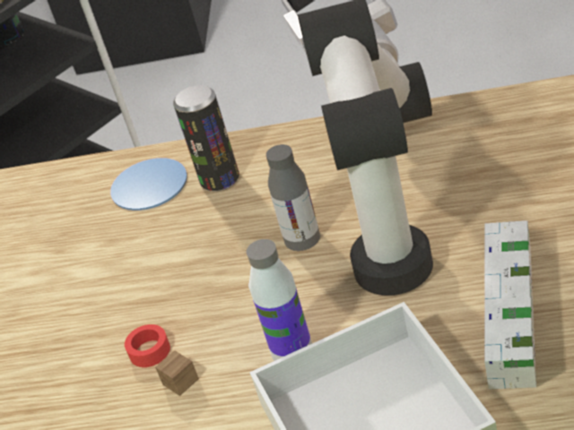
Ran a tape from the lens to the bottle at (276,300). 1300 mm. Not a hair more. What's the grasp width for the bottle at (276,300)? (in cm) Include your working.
Distance: about 130.0 cm (your figure)
Edges: (255, 303), (296, 290)
Span in pixels = sqrt((296 - 255)^2 + (303 - 290)^2) = 43 px
Focal length: about 1140 px
Physical span = distance * span in pixels / focal length = 130.0 * 43 / 1140 = 4.9 cm
